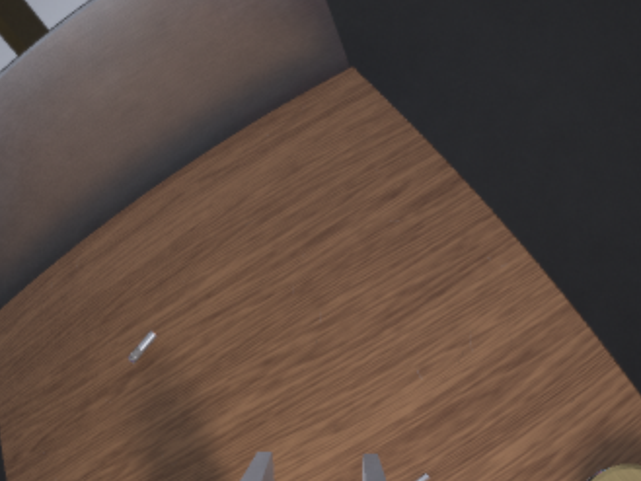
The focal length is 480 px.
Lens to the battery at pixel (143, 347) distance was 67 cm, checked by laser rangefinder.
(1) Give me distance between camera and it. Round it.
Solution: 67 cm.
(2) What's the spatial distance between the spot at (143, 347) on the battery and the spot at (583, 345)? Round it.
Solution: 60 cm.
